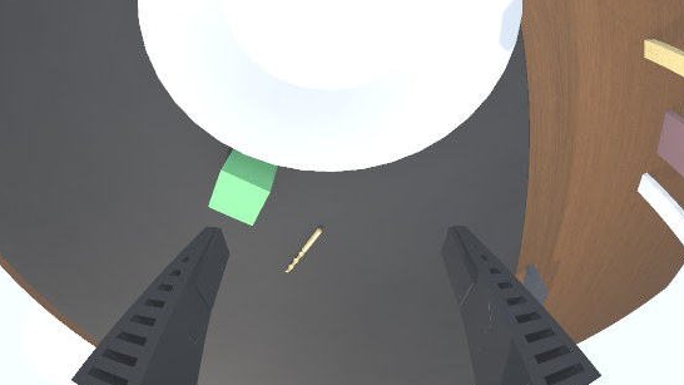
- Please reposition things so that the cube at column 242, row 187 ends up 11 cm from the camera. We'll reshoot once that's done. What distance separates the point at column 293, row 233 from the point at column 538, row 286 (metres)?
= 1.672
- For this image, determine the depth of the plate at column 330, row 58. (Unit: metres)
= 0.126
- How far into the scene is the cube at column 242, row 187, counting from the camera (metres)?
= 0.141
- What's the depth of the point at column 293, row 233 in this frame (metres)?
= 0.2
